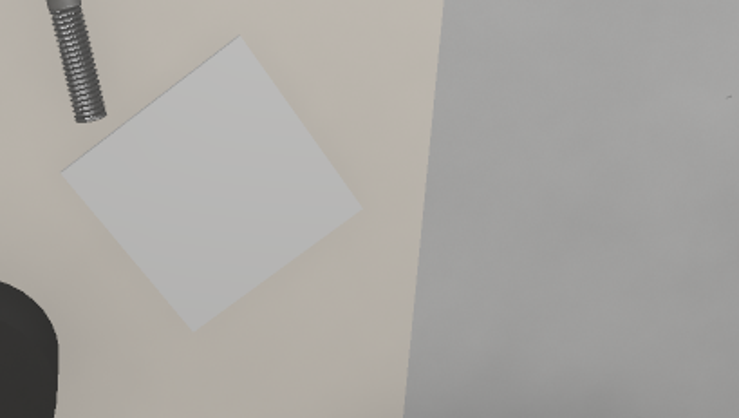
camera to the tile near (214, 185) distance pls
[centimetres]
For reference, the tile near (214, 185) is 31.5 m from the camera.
It looks closer to 31.5 centimeters, so I'd double-check that 31.5 m.
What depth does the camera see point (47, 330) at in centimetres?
30.5 centimeters.
